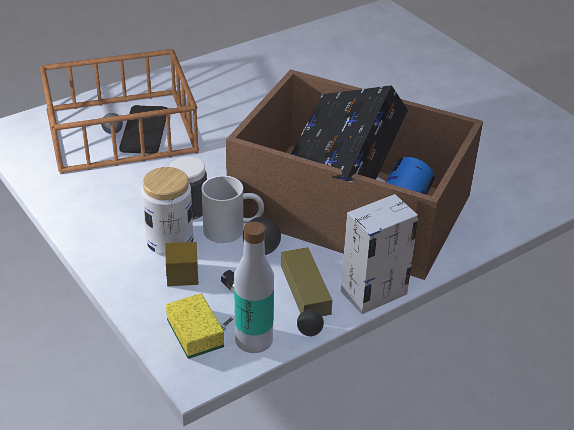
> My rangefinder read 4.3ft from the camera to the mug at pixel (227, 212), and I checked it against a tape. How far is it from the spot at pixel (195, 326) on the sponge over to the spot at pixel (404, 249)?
0.9ft.
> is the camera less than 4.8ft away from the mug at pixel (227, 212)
Yes.
